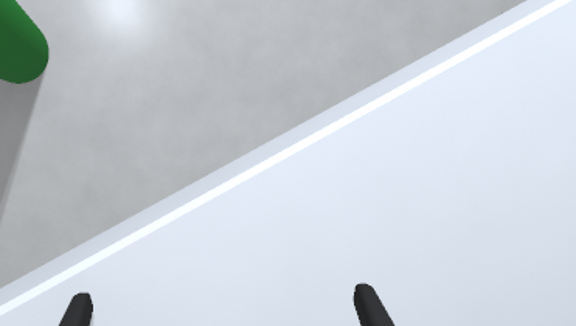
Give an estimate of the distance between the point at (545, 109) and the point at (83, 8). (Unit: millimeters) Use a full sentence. The vector from the point at (545, 109) to the point at (83, 8) has a length of 677 mm.
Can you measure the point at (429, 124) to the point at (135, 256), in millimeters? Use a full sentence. The vector from the point at (429, 124) to the point at (135, 256) has a length of 97 mm.
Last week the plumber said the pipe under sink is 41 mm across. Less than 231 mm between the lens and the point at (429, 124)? Yep
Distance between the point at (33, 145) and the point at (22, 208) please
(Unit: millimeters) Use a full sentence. As the crow flies, the point at (33, 145) to the point at (22, 208) is 96 mm.
